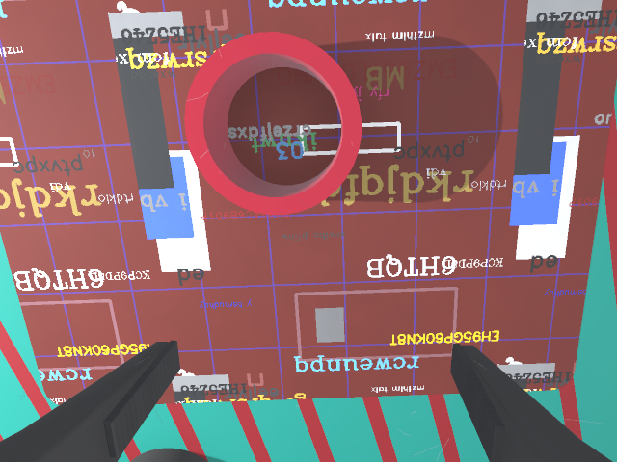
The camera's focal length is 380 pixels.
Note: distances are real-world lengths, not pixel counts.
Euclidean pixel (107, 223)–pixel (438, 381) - 10.9 inches
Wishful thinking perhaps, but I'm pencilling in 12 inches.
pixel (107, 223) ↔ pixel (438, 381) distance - 10.9 inches
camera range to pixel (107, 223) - 11.2 inches
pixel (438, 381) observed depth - 11.8 inches
